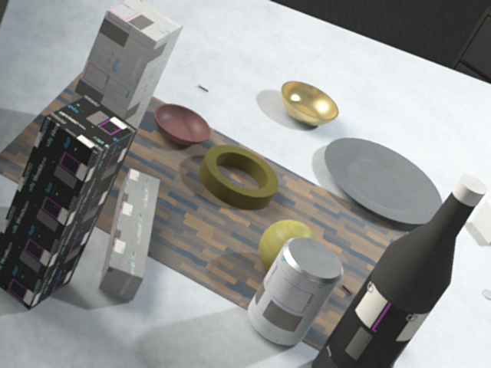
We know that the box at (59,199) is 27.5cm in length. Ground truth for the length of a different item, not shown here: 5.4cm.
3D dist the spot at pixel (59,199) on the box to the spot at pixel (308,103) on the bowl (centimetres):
87.6
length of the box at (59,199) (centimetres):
27.5
